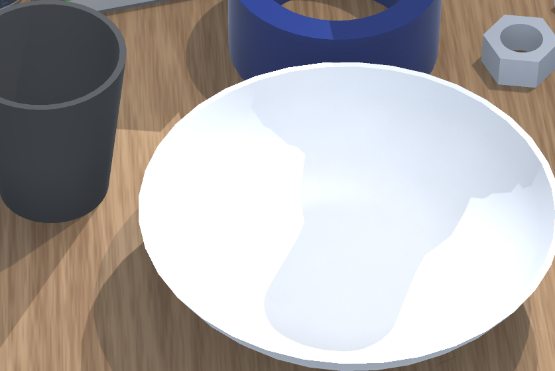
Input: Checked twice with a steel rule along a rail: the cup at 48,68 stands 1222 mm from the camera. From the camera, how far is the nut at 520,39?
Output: roughly 1297 mm
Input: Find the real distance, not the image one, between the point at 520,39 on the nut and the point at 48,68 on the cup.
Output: roughly 235 mm
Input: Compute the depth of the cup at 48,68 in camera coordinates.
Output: 1222 mm
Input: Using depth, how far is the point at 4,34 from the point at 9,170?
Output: roughly 62 mm
